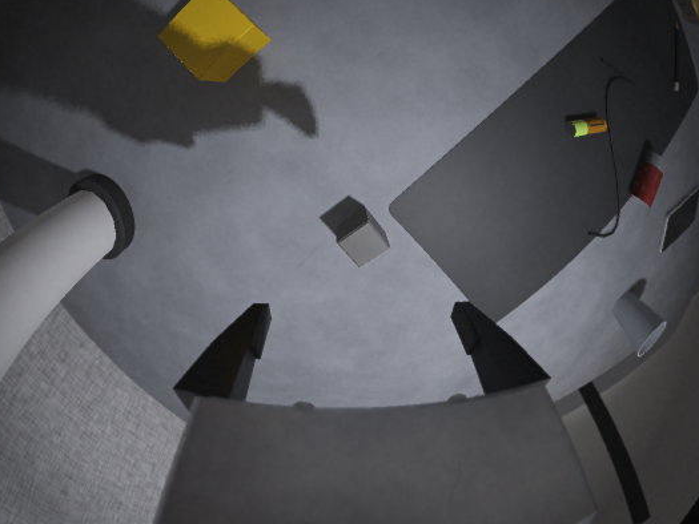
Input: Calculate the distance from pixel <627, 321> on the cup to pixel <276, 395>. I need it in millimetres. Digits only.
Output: 565
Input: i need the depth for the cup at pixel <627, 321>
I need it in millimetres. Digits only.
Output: 282
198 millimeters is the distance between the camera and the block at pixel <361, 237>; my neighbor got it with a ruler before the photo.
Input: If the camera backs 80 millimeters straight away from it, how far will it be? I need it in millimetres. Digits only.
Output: 278
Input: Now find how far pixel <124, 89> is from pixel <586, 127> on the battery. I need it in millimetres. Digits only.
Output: 397
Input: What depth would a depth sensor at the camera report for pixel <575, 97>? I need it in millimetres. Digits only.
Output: 161
